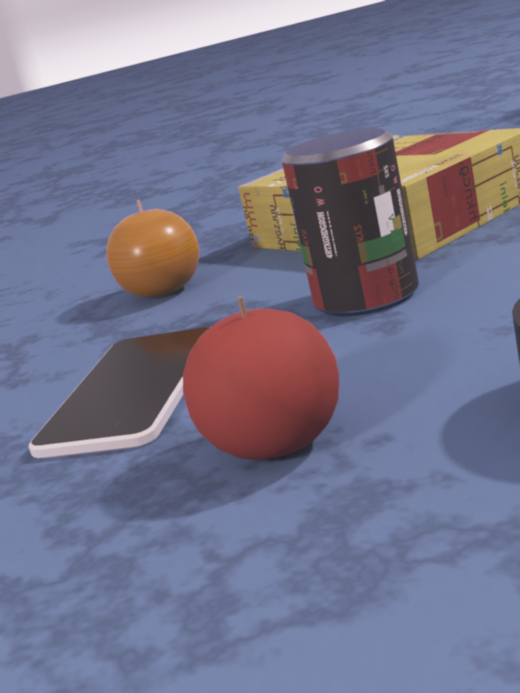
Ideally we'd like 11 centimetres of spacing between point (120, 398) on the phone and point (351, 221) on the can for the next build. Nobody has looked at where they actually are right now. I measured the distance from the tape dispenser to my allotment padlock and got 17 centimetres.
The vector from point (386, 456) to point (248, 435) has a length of 6.5 centimetres.
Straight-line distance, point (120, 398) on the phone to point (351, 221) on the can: 18.2 centimetres.
